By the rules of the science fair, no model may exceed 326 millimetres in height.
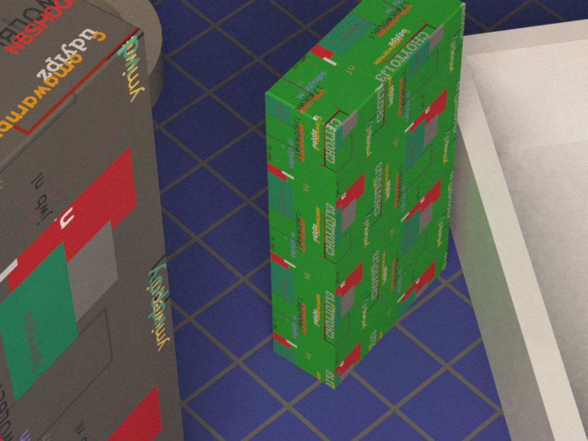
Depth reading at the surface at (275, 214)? 845 millimetres
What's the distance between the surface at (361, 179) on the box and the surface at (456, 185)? 128 millimetres
